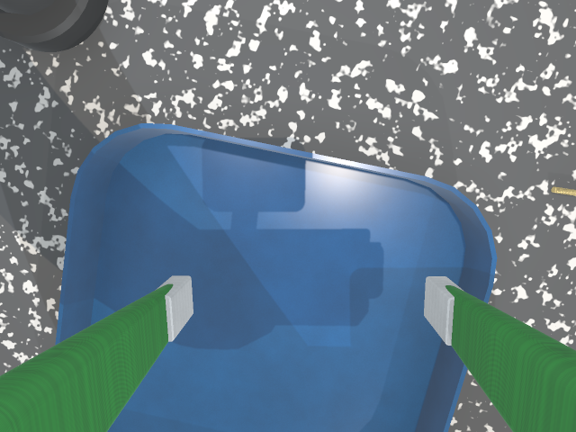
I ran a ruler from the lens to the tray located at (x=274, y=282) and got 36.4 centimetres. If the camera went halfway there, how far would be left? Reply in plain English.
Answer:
It works out to 18.2 centimetres.
